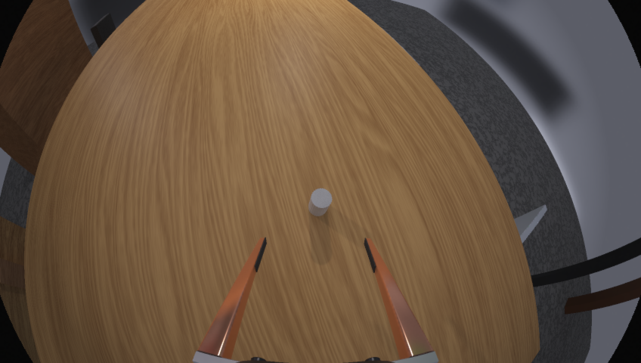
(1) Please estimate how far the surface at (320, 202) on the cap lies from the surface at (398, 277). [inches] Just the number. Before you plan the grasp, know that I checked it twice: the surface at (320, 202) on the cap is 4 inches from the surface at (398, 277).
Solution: 4
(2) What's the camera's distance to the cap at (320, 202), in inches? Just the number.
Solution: 6.6
